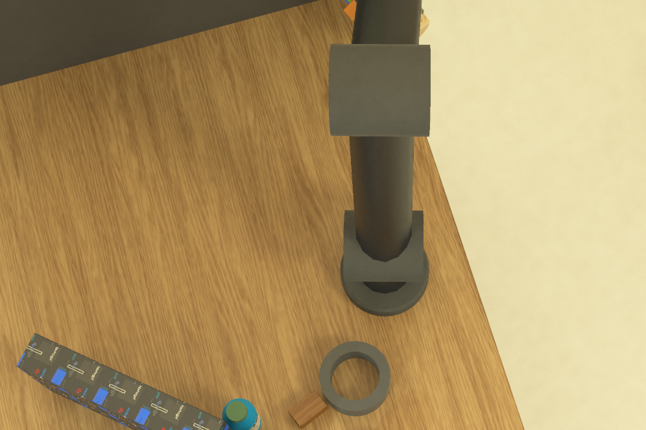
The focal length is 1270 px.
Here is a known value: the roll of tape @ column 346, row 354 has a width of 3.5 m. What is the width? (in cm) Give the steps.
3.5 m can't be right, so I'll go by the picture.
Distance ≈ 194.3 cm
Endpoints: (319, 378), (390, 378)
Size in pixels = 390 − 319 = 71 px
Physical size = distance × size in pixels ÷ focal length = 194.3 × 71 ÷ 1270 = 10.9 cm
